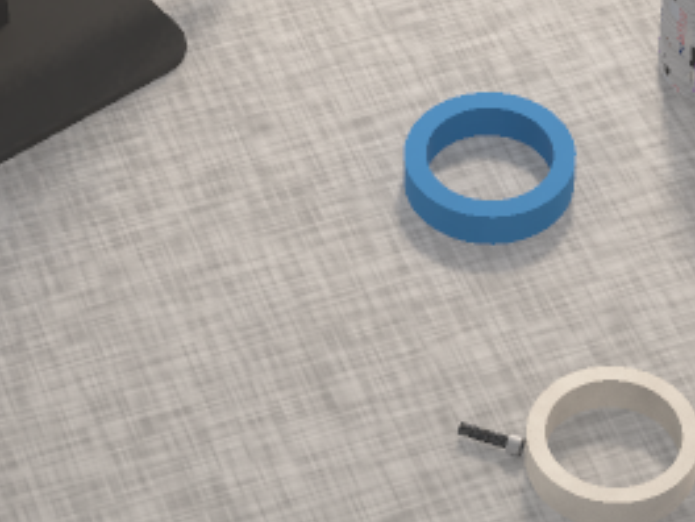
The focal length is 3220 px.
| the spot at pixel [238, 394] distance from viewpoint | 6 ft. |
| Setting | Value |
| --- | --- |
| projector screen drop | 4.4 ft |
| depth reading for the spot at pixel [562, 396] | 5.9 ft. |
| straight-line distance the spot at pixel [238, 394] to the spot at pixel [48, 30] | 1 ft. |
